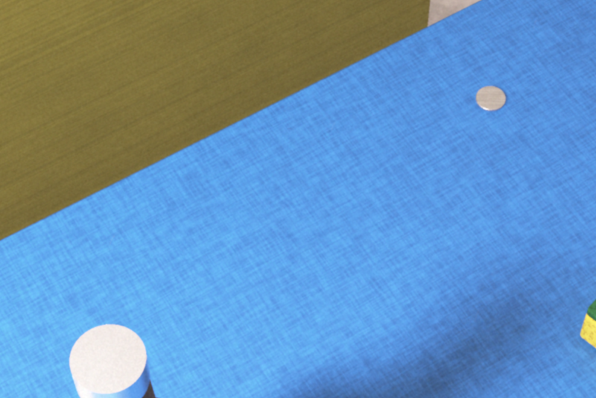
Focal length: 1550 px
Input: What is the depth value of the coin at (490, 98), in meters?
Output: 1.039 meters
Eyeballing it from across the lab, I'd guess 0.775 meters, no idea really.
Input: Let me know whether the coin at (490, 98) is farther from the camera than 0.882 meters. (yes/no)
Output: Yes
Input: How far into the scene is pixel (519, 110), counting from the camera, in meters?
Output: 1.036 meters
